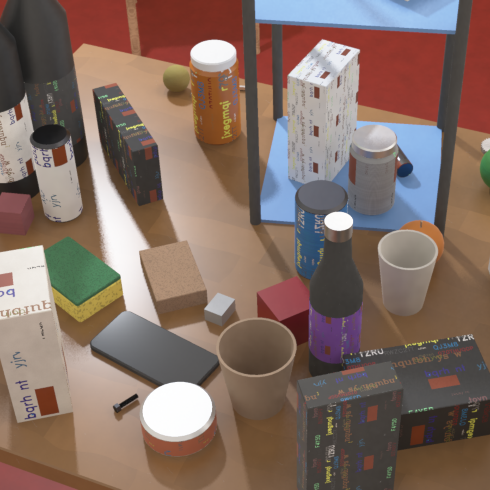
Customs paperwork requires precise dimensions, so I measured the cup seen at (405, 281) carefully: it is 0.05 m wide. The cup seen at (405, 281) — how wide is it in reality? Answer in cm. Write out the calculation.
Actual size ≈ 5.0 cm, as given
Answer: 5.0 cm
